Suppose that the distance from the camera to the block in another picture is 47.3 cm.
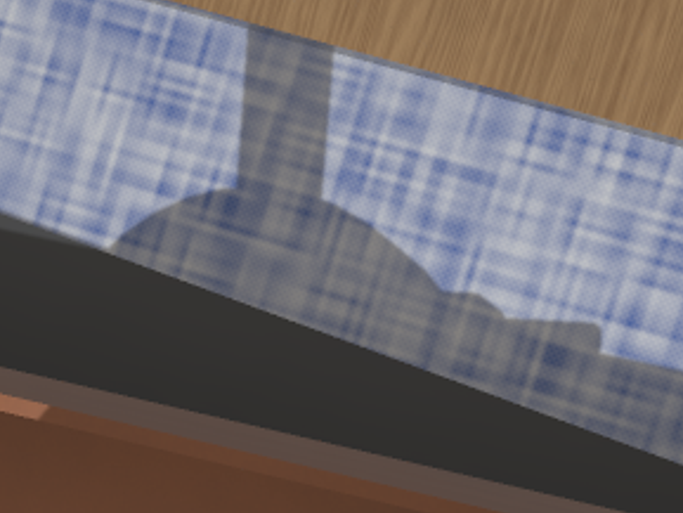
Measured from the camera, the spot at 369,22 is 113.4 cm away.
